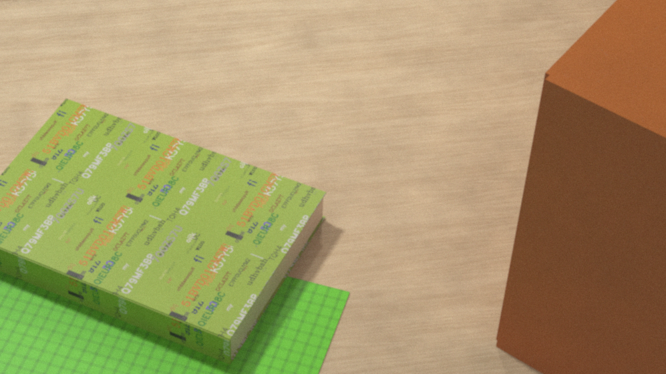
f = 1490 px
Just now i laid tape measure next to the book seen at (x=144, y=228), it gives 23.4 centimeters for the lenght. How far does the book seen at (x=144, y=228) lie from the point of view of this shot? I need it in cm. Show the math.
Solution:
Physical size ≈ 23.4 cm (your figure)
Edge pixels: (6, 168), (284, 280)
Size in pixels = √((284 - 6)² + (280 - 168)²) = 300 px
Depth = focal length · physical size / size in pixels = 1490 · 23.4 / 300 = 116.2 cm
